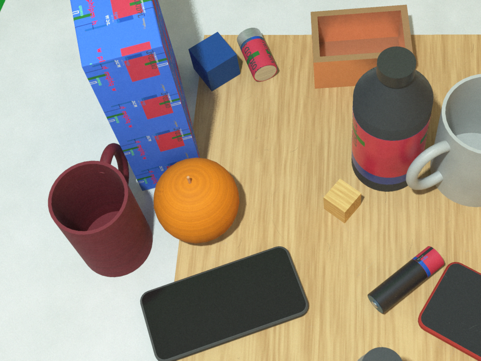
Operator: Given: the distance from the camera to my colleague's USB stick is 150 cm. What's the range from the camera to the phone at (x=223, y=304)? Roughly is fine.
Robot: 72 cm
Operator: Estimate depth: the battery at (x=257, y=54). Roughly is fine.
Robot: 82 cm
